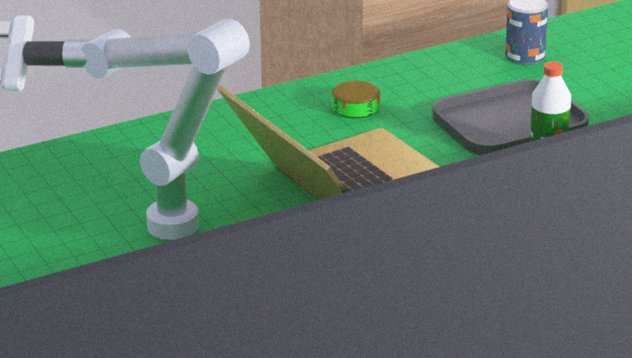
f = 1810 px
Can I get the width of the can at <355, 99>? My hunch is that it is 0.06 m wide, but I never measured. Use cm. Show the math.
Distance from the camera ~ 315.2 cm
Edge pixels: (332, 99), (379, 99)
Span in the image = 379 - 332 = 47 px
Real span = distance from the camera * span in the image / focal length = 315.2 * 47 / 1810 = 8.2 cm
